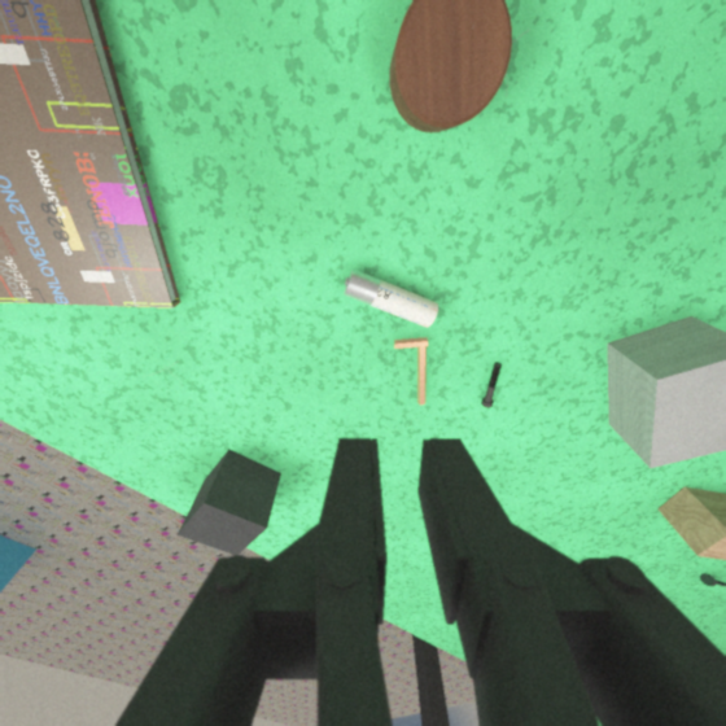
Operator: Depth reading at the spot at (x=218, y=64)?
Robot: about 127 mm
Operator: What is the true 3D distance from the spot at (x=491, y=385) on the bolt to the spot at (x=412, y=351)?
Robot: about 57 mm
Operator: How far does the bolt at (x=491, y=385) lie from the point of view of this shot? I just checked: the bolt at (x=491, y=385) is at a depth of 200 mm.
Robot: 200 mm
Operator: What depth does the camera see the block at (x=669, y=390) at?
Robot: about 162 mm
